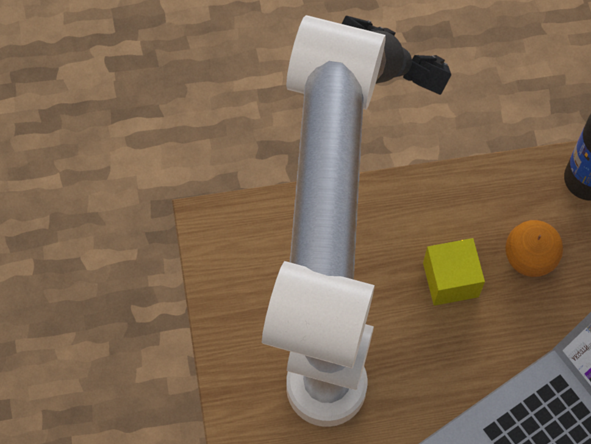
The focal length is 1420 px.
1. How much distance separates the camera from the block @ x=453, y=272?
roughly 161.5cm
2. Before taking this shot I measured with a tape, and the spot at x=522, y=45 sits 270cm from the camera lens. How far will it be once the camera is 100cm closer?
170cm
